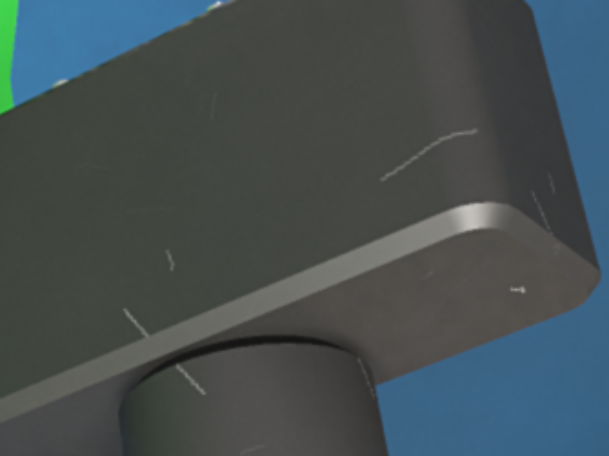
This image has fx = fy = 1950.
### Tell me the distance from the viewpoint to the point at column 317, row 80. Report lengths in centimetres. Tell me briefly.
It's about 31.5 cm away.

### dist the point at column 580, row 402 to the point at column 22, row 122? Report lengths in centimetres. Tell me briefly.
The distance is about 99.1 cm.

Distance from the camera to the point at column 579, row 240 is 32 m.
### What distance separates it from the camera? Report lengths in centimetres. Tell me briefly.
It looks closer to 31.9 cm, so I'd double-check that 32 m.

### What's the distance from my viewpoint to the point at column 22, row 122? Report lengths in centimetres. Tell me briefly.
34.7 cm.

